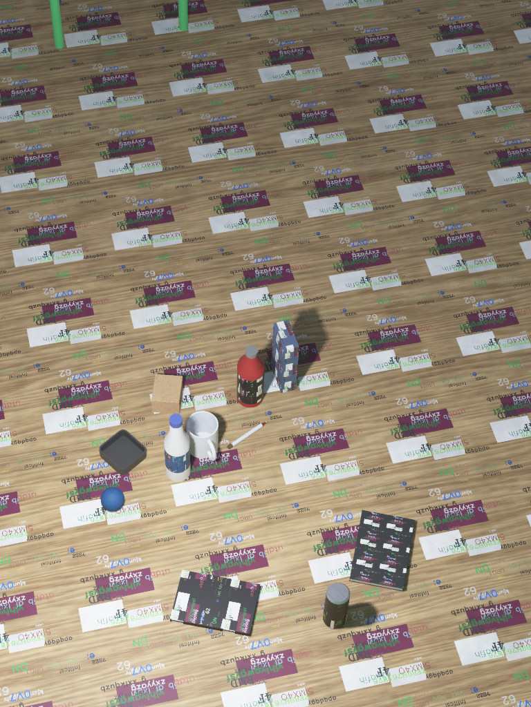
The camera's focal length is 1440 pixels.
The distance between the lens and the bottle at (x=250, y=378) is 11.5 feet.
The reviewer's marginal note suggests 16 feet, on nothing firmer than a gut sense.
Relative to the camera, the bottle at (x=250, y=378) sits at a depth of 11.5 feet.
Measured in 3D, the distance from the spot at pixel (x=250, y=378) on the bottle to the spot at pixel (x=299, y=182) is 2.6 feet.
